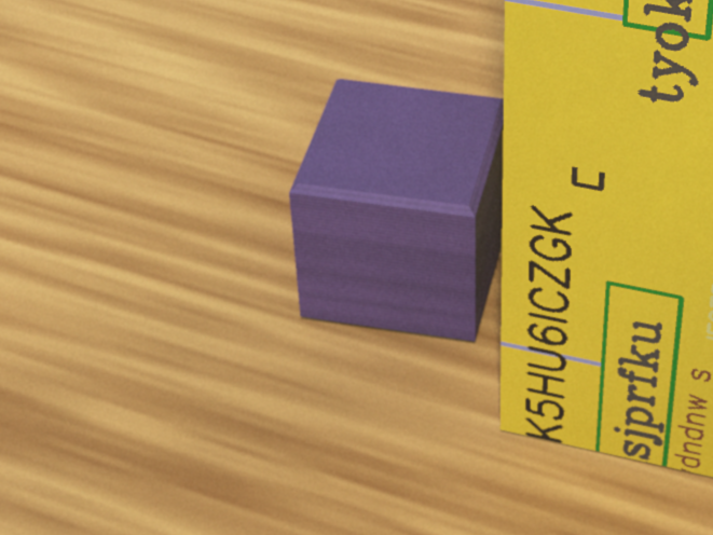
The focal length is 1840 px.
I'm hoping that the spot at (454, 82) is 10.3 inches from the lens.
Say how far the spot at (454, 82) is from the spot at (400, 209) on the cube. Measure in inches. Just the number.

2.7

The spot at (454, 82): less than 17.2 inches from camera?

yes

